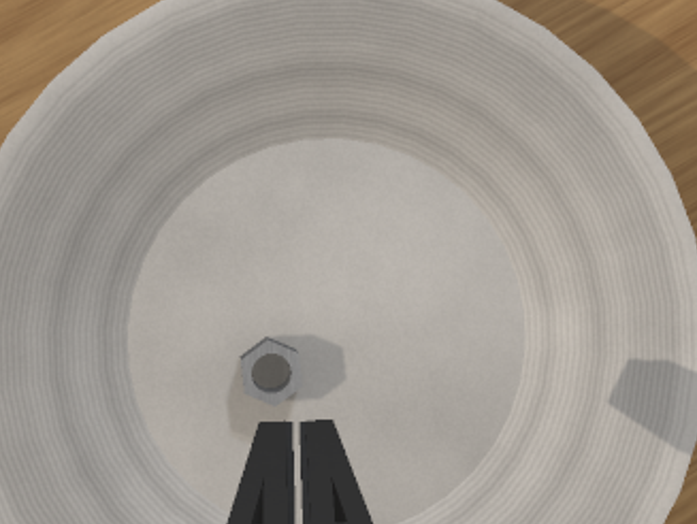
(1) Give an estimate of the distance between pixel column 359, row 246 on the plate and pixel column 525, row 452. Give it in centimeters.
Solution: 6.1cm.
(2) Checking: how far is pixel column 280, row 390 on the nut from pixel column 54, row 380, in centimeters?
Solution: 4.9cm.
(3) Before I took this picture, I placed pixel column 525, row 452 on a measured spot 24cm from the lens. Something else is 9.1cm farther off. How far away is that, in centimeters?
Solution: 33.1cm.
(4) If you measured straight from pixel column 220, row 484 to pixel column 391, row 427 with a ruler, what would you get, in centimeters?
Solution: 4.4cm.
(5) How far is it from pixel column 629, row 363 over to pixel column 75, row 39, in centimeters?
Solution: 15.4cm.
